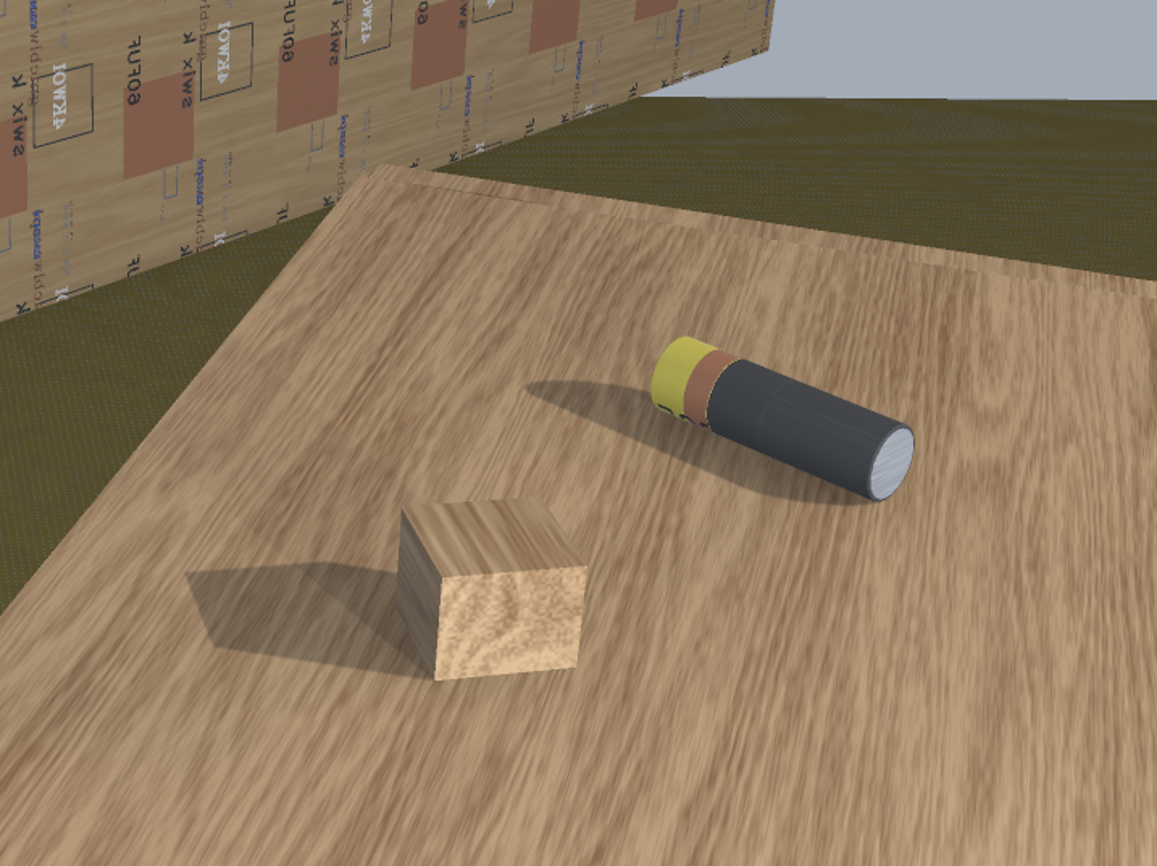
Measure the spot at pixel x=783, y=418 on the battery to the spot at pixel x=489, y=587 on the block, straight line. 13.3 centimetres
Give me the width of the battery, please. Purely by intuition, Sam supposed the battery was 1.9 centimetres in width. 2 centimetres
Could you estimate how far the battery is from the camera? 61.7 centimetres
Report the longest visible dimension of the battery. 7.2 centimetres
